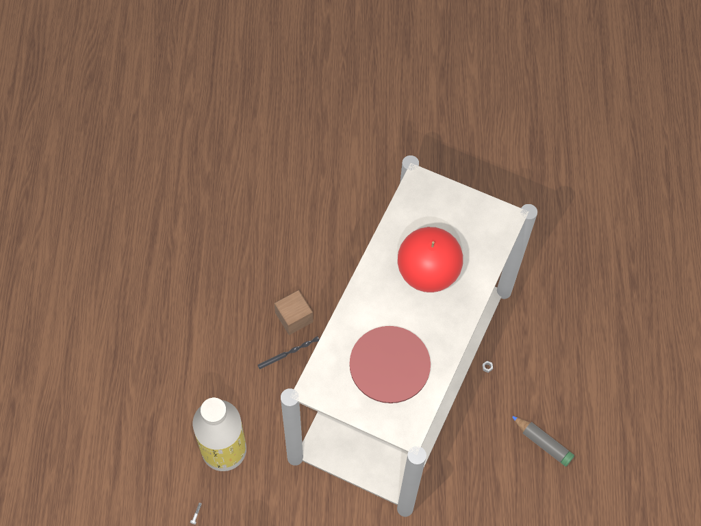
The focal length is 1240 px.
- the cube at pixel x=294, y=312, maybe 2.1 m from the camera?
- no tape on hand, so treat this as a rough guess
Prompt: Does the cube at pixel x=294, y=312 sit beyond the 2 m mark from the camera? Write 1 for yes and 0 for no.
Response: 0

